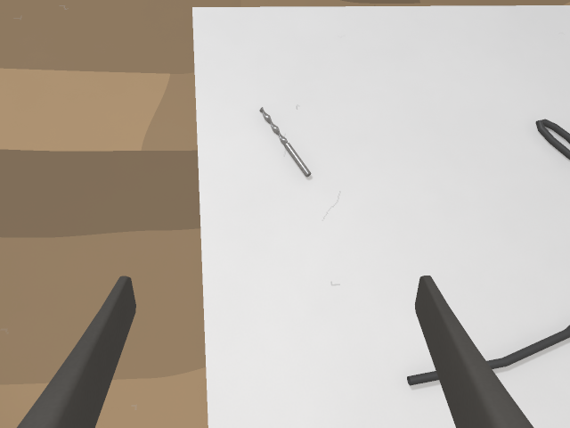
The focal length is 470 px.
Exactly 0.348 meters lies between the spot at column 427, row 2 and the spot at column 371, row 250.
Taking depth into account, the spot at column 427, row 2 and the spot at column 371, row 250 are 0.348 meters apart.
